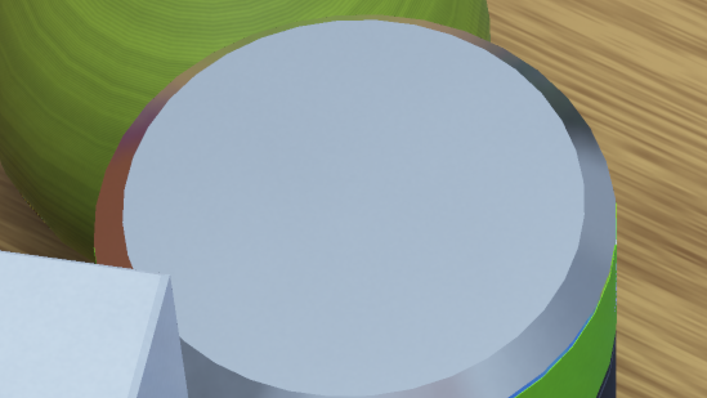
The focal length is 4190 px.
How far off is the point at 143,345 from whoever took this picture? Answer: 0.47 m.
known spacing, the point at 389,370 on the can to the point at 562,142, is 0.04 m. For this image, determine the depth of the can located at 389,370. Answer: 0.51 m.
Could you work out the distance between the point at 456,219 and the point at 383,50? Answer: 0.03 m.
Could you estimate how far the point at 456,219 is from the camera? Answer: 0.52 m.
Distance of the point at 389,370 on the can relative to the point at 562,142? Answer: 0.04 m.
